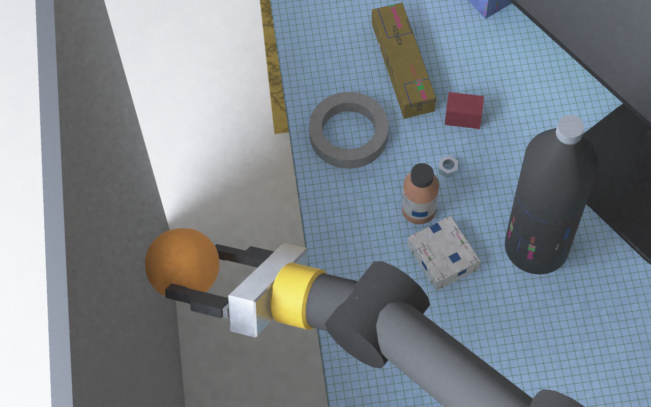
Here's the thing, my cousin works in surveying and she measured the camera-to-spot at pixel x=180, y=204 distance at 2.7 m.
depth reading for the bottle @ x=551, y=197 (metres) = 1.56
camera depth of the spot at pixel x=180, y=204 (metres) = 2.7
